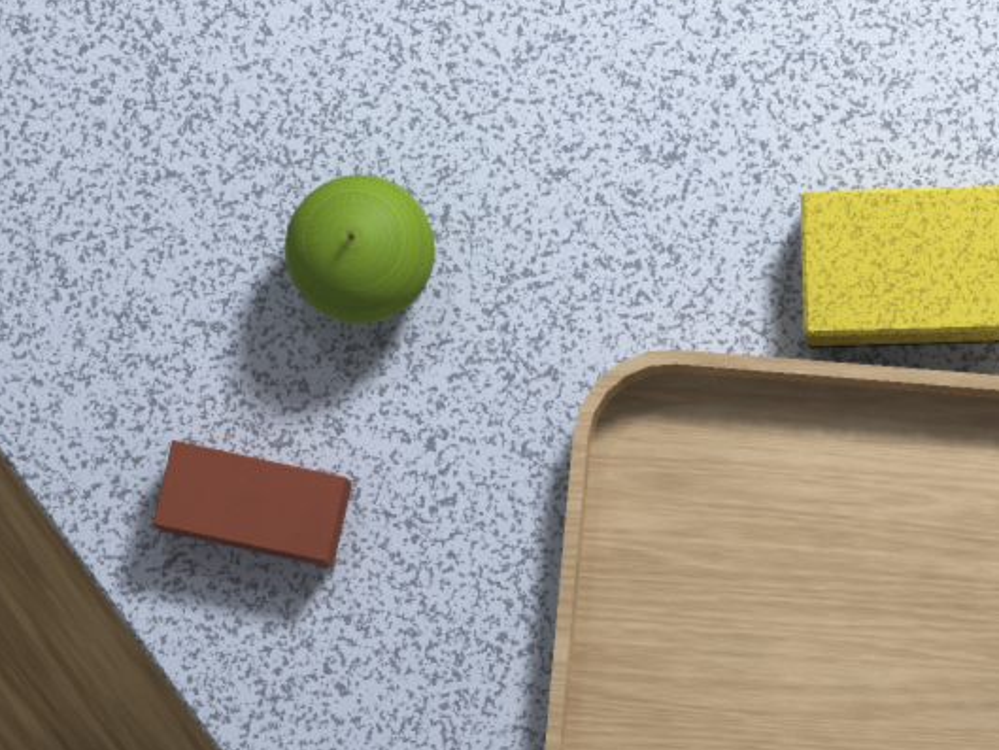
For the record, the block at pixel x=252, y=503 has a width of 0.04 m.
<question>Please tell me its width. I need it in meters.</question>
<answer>0.04 m</answer>
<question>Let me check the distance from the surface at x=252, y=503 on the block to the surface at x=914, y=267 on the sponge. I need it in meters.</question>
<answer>0.31 m</answer>
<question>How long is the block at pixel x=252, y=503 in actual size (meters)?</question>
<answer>0.08 m</answer>
